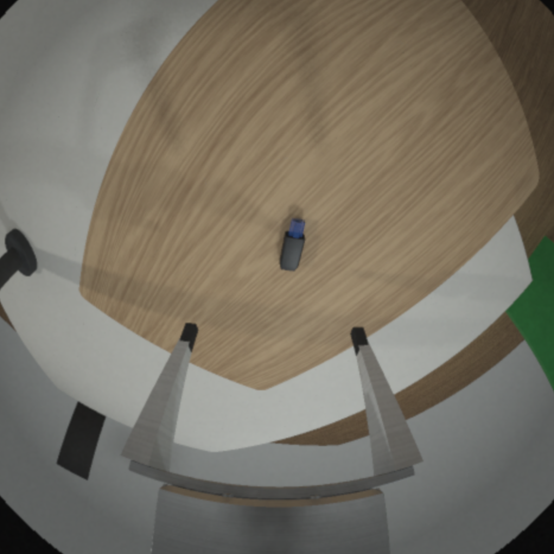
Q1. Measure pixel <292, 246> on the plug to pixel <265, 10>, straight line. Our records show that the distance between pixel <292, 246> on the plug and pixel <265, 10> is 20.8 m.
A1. It looks closer to 20.8 cm, so I'd double-check that 20.8 m.

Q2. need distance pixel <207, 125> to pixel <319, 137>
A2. approx. 9.1 cm

